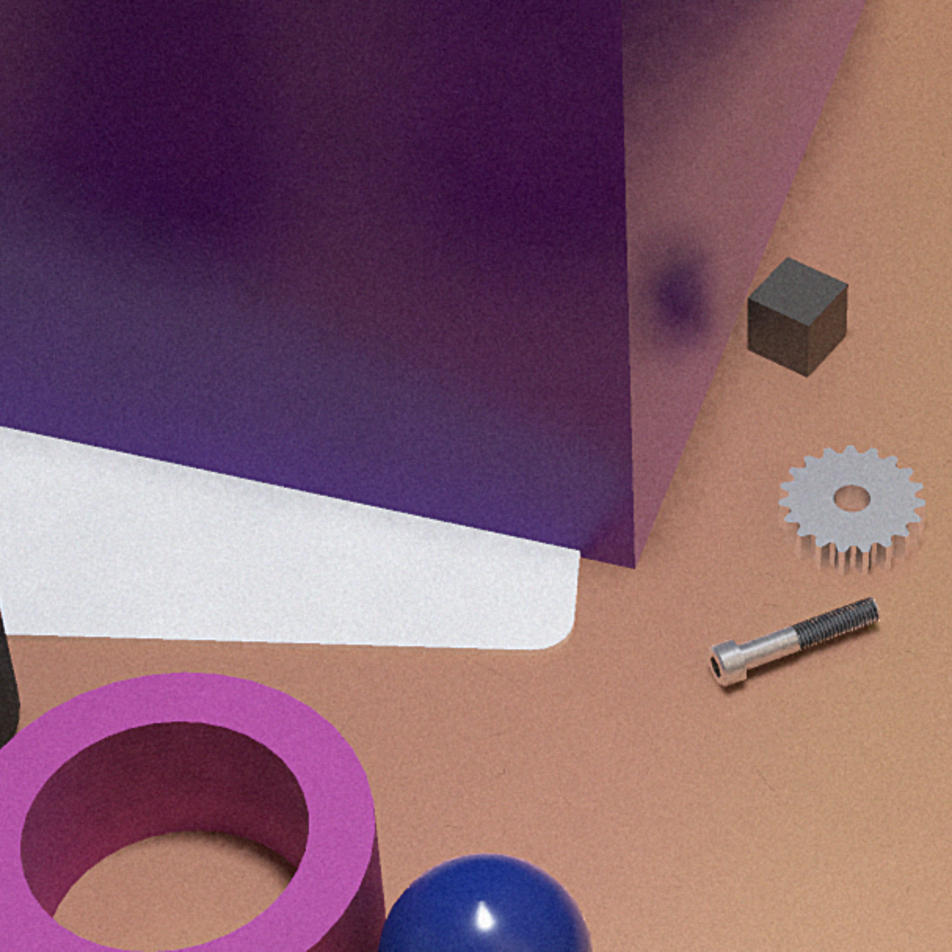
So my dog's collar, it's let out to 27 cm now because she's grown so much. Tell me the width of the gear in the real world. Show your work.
Depth ≈ 105.4 cm
Edges: (778, 510), (924, 510)
Span in pixels = 924 - 778 = 146 px
Focal length ≈ 3500 px
Physical span = depth × span in pixels / focal length = 105.4 × 146 / 3500 = 4.4 cm
